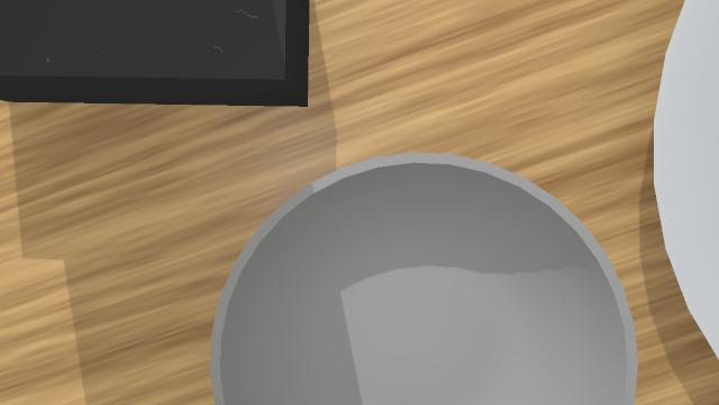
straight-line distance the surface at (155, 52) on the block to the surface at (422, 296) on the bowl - 0.111 metres
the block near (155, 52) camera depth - 0.115 metres
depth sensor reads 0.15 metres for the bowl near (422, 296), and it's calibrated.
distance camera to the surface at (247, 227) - 0.155 metres
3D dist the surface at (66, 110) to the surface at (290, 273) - 0.1 metres
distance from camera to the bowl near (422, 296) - 0.15 metres
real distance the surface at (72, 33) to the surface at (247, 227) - 0.076 metres
